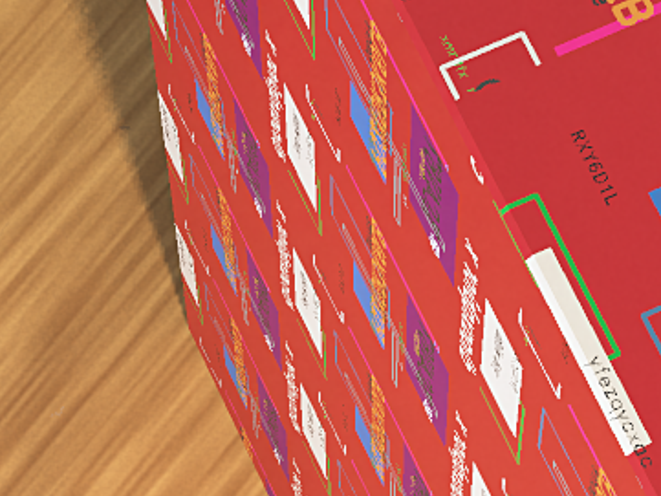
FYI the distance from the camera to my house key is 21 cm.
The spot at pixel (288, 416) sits 62.7 cm from the camera.
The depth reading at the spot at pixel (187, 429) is 70.9 cm.
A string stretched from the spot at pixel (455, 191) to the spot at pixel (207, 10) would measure 12.4 cm.
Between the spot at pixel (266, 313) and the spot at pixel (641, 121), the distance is 21.2 cm.
